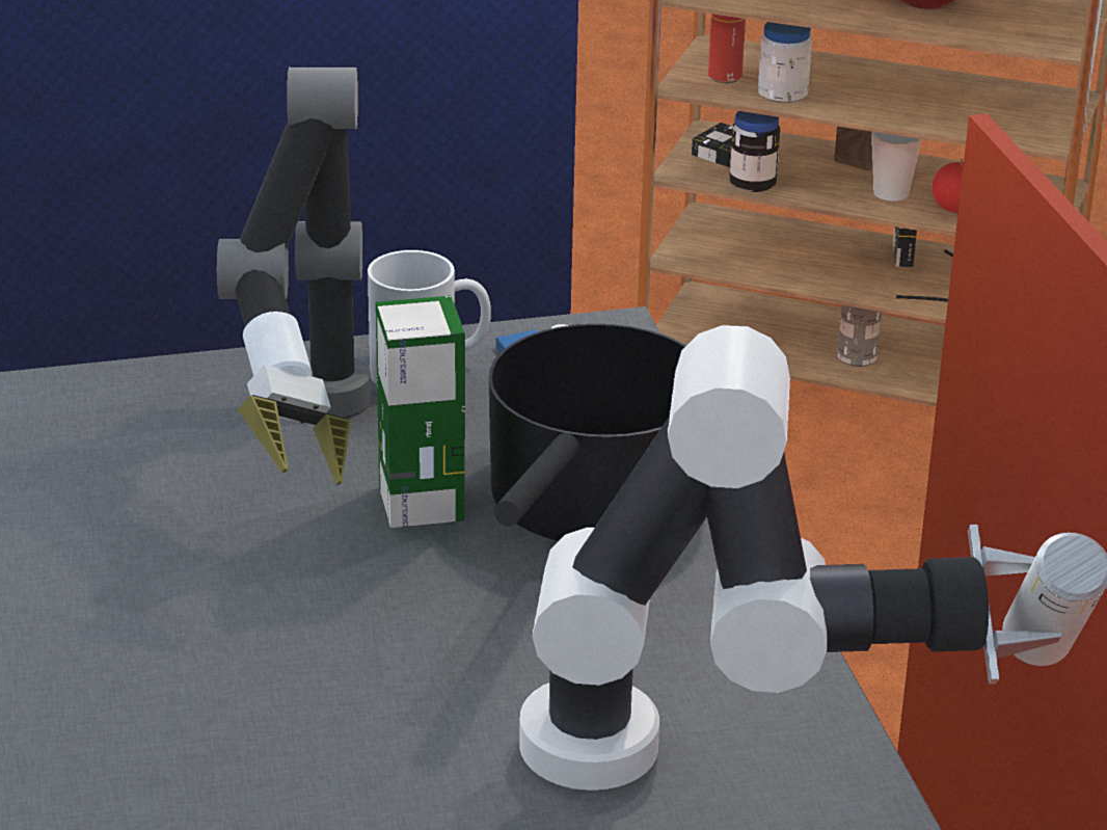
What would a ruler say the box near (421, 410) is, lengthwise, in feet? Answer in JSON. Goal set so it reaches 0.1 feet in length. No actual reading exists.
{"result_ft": 0.7}
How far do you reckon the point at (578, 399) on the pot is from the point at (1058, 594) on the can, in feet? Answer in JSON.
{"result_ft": 2.2}
